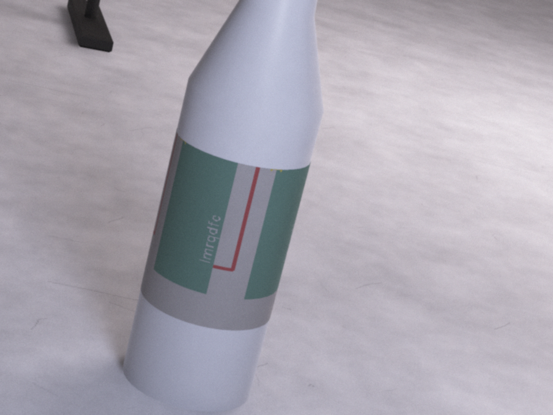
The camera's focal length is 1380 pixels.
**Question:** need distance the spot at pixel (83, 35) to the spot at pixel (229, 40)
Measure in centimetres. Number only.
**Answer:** 66.1

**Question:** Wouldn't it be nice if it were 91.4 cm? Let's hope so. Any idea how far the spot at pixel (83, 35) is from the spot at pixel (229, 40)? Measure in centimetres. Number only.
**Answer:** 66.1

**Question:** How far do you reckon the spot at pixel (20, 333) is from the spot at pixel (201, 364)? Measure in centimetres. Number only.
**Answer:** 9.5

